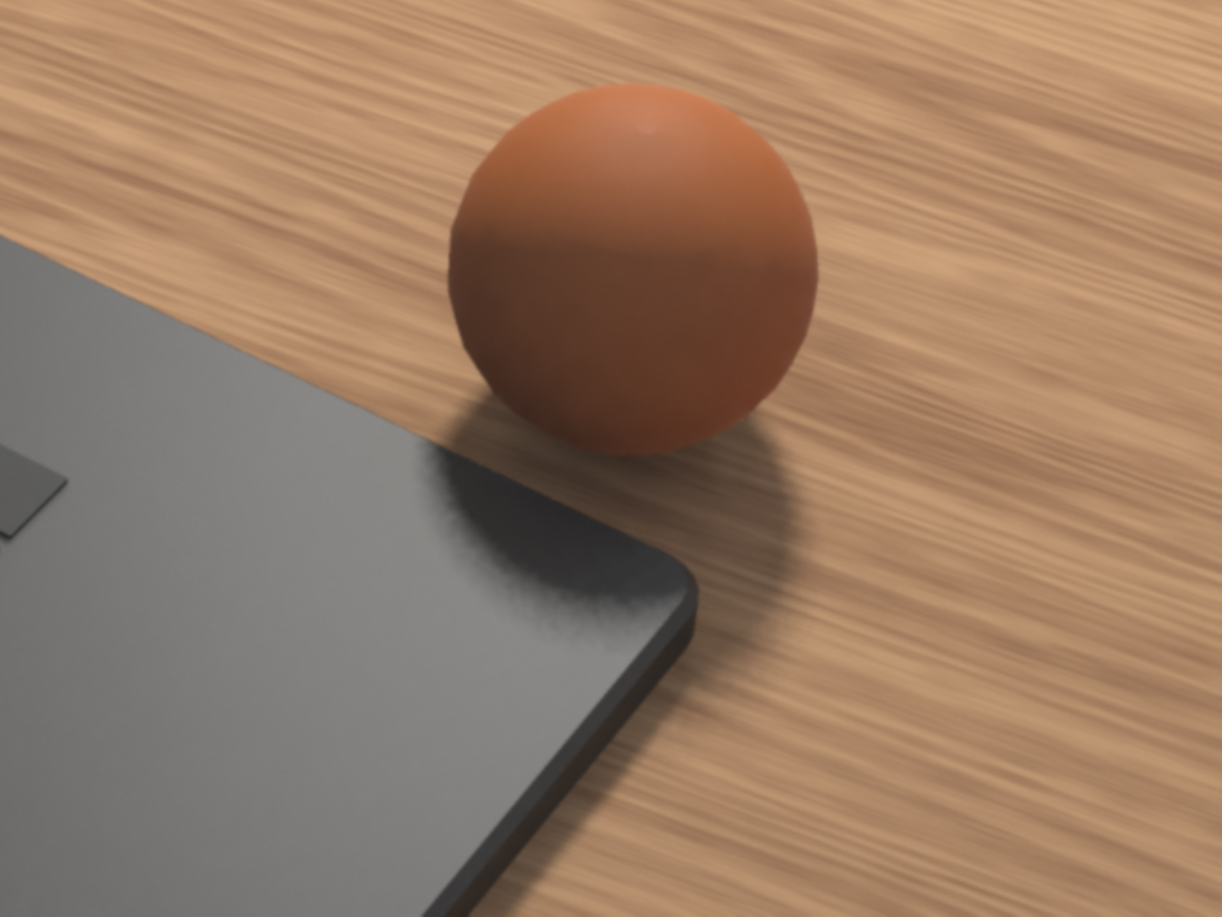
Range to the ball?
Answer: 0.69 m
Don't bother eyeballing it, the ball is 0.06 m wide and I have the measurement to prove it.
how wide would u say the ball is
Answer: 0.06 m
